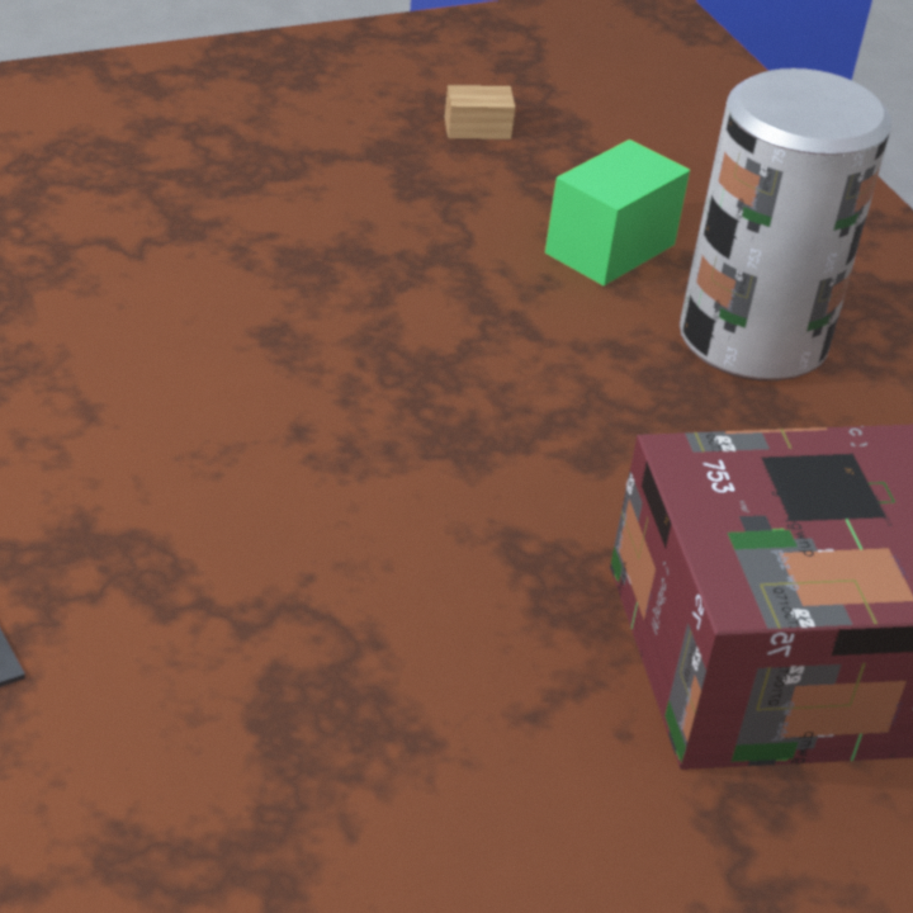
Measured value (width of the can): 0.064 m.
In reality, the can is 0.064 m wide.
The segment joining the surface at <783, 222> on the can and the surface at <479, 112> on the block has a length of 0.234 m.
